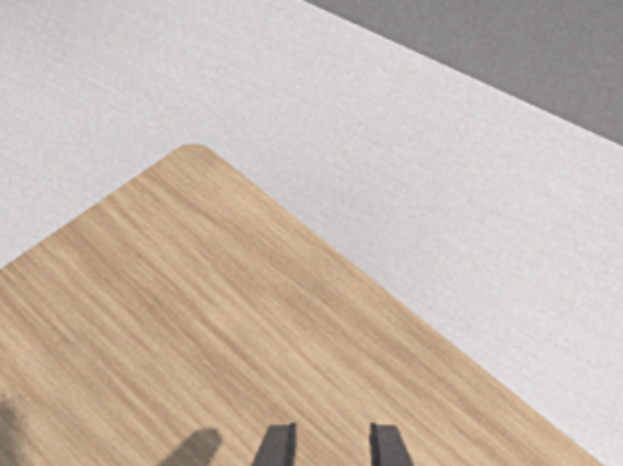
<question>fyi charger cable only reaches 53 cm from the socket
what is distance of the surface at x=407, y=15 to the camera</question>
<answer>147.7 cm</answer>
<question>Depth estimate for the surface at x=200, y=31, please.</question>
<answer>34.5 cm</answer>
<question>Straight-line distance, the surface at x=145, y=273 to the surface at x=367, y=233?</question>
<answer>8.9 cm</answer>
